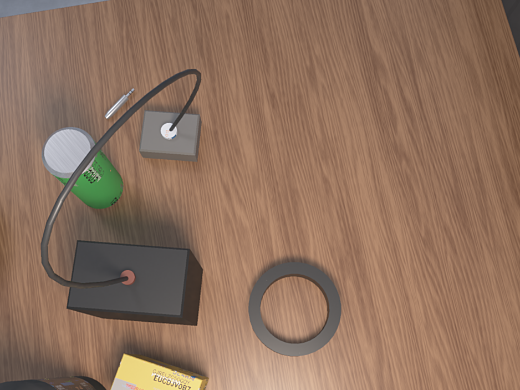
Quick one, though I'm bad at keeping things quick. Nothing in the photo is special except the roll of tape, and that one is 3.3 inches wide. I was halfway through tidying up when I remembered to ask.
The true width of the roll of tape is 3.3 inches.
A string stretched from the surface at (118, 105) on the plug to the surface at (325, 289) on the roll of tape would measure 10.9 inches.
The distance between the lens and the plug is 24.5 inches.
